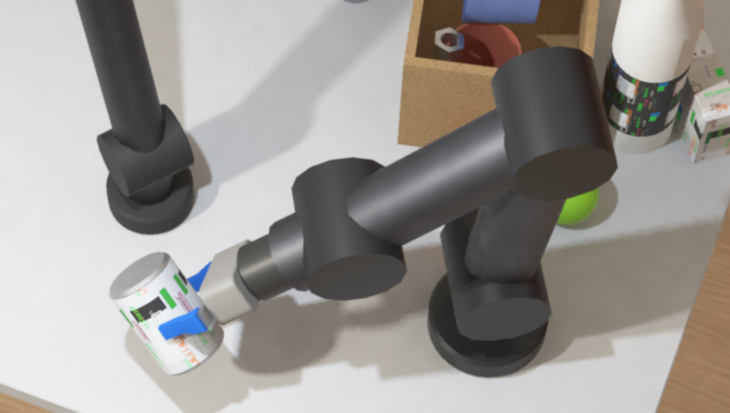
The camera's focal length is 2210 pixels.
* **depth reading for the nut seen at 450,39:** 2.46 m
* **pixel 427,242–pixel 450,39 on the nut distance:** 0.23 m
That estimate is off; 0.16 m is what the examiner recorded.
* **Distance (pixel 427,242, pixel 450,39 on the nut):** 0.16 m
